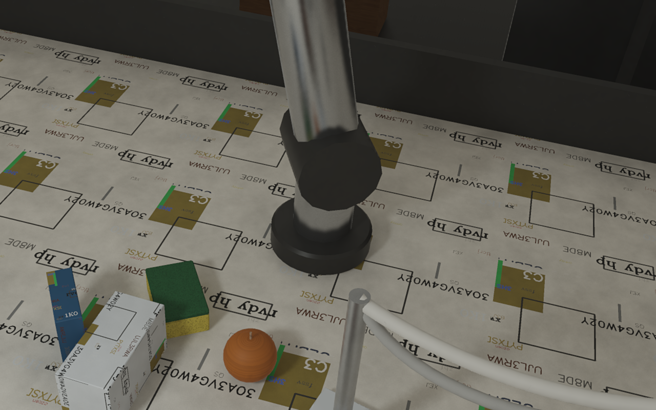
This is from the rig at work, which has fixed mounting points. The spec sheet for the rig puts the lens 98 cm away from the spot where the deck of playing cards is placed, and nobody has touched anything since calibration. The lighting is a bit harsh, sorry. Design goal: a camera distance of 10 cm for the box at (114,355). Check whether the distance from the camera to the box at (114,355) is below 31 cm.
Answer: no
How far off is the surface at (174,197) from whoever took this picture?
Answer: 113 cm
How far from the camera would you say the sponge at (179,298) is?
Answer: 93 cm
